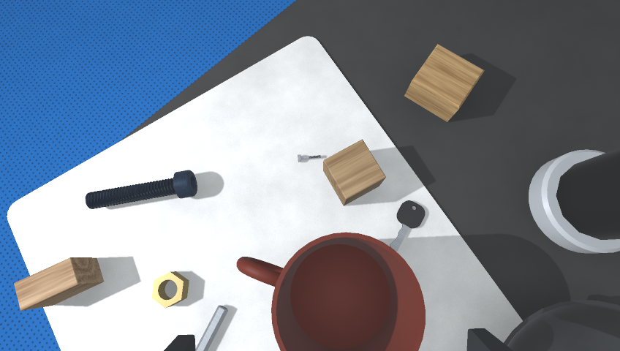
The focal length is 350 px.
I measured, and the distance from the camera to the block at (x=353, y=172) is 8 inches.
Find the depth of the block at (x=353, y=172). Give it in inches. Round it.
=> 8 inches
